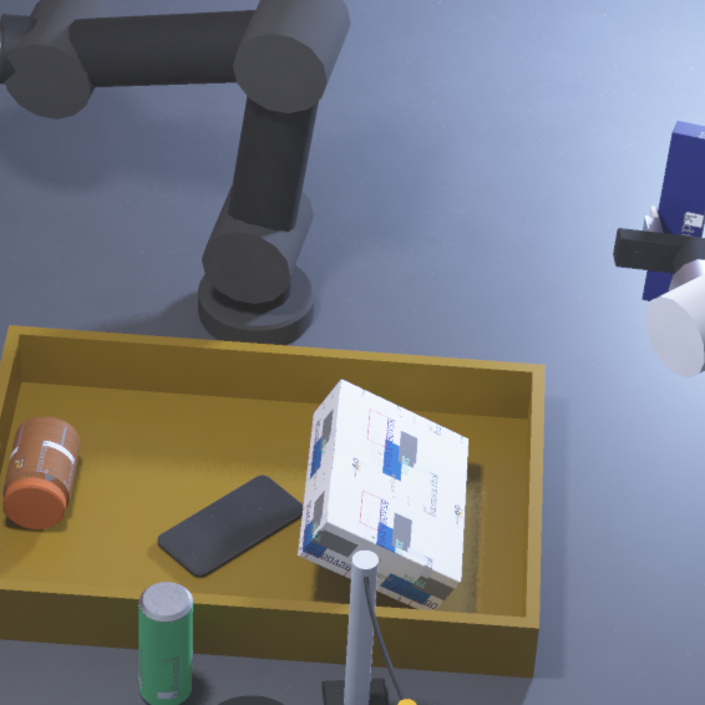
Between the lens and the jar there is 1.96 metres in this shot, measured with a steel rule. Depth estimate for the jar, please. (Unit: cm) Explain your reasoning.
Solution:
Distance from the camera = 196.0 cm (from the question)
There's nothing to calculate: the depth is 196.0 cm.
